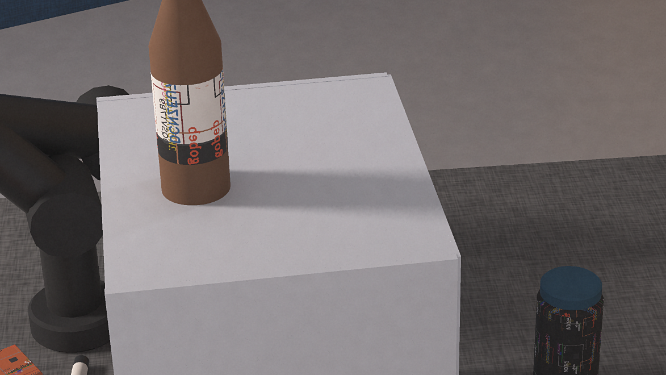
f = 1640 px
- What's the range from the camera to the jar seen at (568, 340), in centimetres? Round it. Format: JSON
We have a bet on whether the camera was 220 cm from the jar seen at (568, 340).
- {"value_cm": 167}
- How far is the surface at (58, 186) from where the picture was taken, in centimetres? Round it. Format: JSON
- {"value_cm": 175}
